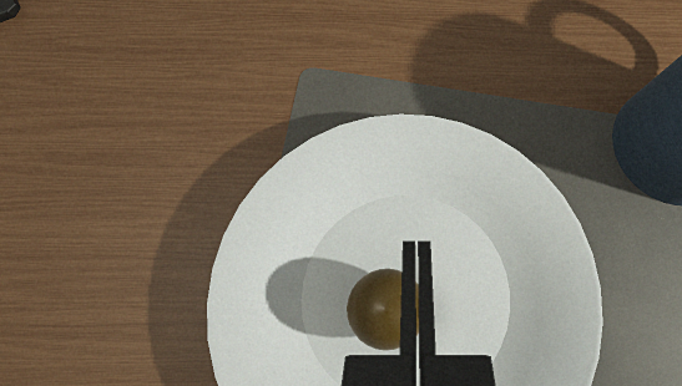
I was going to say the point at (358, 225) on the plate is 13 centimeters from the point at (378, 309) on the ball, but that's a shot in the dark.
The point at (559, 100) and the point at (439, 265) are 14.7 centimeters apart.
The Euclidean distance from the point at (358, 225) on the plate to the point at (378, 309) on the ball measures 6.9 centimeters.
